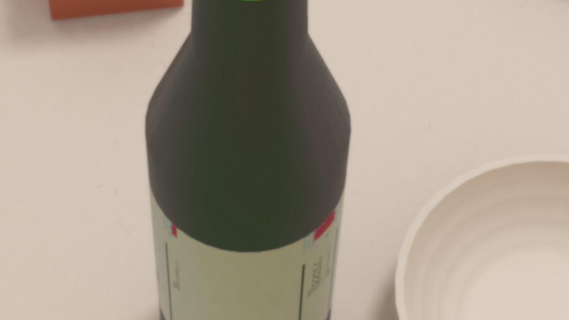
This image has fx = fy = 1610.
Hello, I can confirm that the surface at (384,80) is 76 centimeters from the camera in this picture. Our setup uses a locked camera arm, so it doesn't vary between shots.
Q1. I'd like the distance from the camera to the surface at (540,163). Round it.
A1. Roughly 70 centimeters

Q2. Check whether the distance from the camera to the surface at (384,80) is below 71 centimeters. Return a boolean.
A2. False

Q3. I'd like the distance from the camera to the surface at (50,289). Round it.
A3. Roughly 69 centimeters

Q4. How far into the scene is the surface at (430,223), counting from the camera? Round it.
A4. Roughly 68 centimeters

